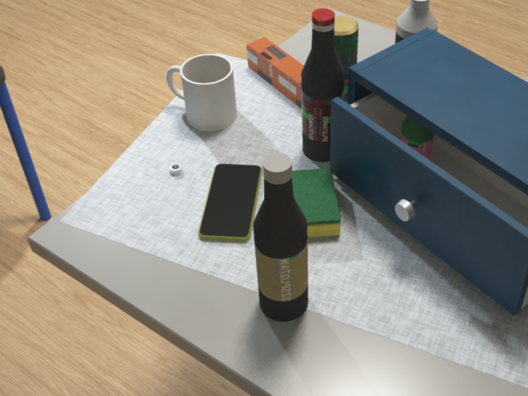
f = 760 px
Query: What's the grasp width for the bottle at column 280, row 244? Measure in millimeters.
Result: 58 mm
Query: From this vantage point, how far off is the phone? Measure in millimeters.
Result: 1044 mm
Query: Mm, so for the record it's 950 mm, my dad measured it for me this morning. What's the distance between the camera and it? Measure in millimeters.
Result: 950 mm
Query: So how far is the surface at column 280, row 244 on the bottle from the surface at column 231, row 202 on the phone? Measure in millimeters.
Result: 223 mm
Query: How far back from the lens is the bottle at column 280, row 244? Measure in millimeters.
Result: 740 mm
